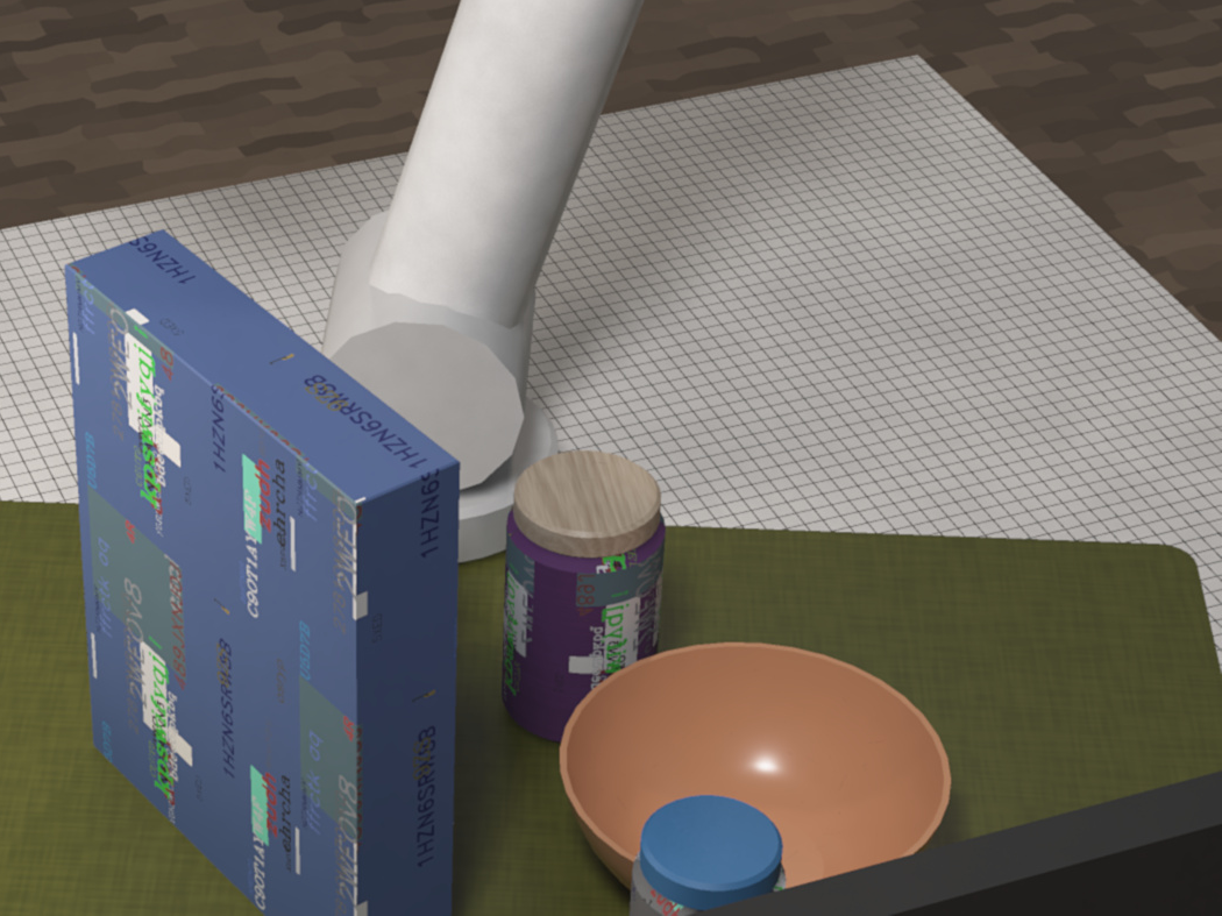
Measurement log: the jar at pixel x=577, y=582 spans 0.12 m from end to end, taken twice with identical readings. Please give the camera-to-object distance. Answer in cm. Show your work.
Actual size ≈ 12.0 cm (as stated)
Edges: (579, 701), (588, 450)
Size in pixels = √((588 - 579)² + (701 - 450)²) = 251 px
Focal length ≈ 3380 px
Distance from the camera = focal length × actual size / size in pixels = 3380 × 12.0 / 251 = 161.6 cm
